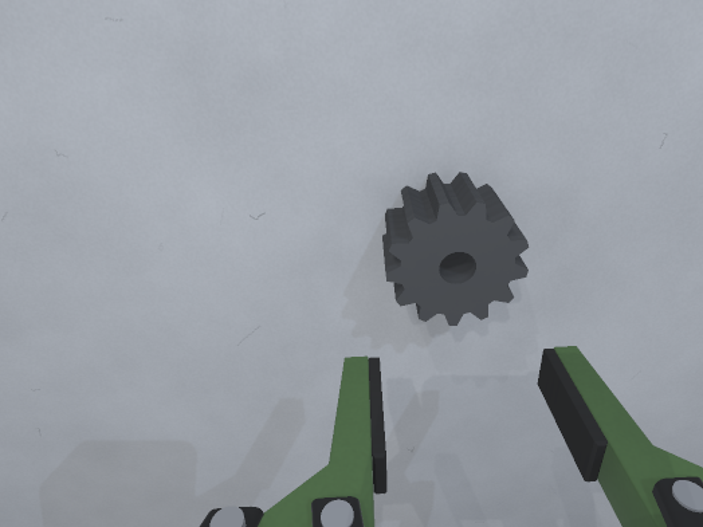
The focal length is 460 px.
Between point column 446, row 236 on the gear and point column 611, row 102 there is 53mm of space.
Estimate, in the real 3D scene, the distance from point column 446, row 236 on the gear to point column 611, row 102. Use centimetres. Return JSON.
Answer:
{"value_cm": 5.3}
